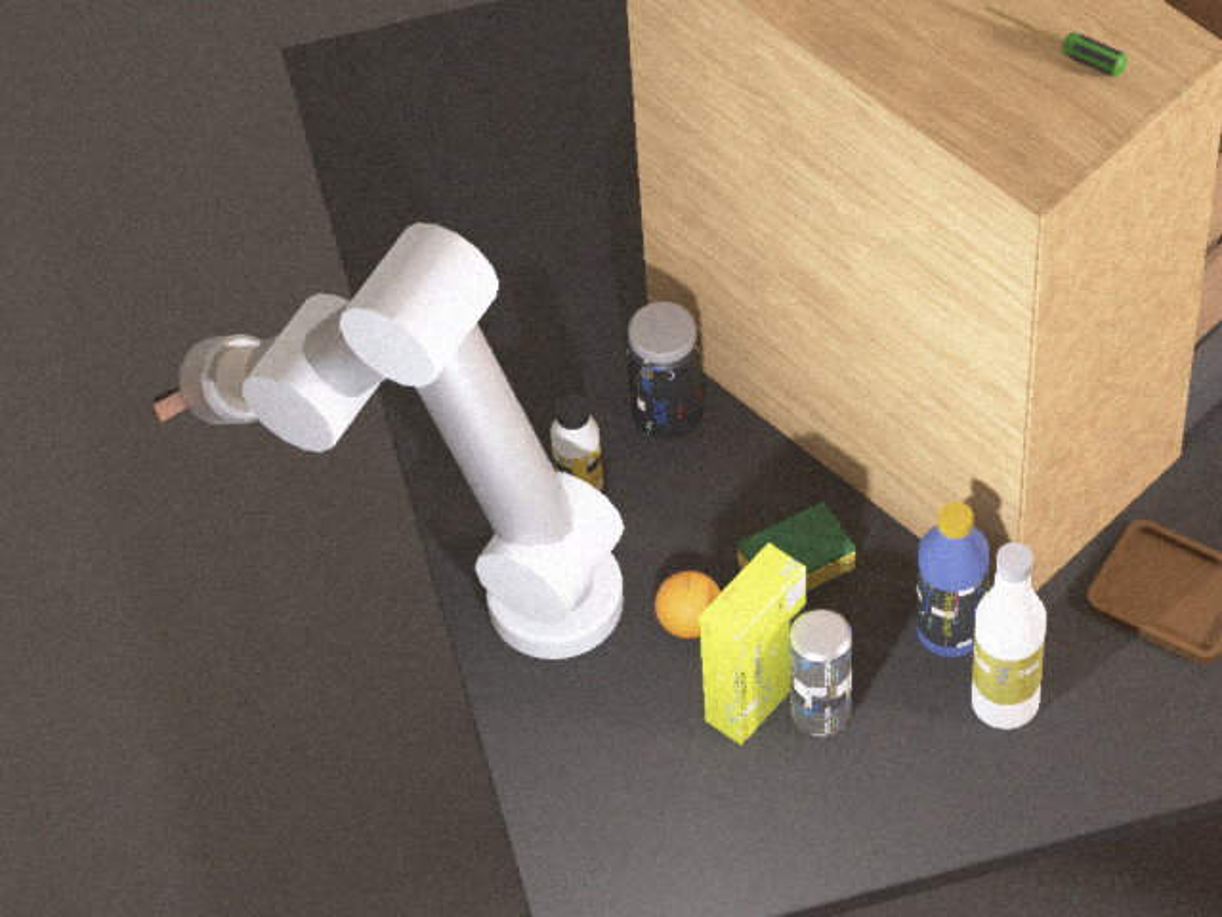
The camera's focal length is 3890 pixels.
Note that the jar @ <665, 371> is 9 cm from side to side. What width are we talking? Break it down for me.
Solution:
Physical span: about 9.0 cm (as stated)
No estimate is needed, so the answer is 9.0 cm.
